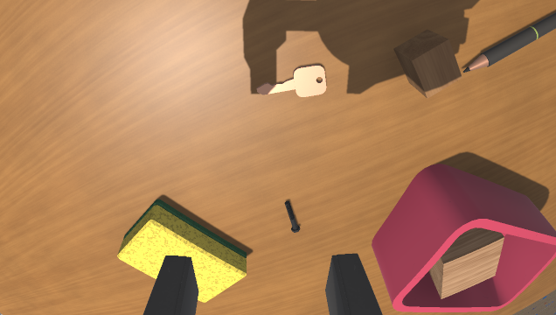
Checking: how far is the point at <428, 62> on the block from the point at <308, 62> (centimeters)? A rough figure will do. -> ~7 cm
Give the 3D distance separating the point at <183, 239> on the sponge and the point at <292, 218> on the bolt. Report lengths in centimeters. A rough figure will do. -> ~8 cm
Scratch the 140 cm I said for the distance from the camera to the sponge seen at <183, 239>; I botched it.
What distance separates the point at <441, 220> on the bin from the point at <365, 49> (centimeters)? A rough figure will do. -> ~12 cm
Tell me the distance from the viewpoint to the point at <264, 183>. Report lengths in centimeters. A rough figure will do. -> ~23 cm
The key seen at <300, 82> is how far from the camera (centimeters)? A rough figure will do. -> ~19 cm
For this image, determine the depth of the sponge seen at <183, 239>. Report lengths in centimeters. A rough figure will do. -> ~23 cm
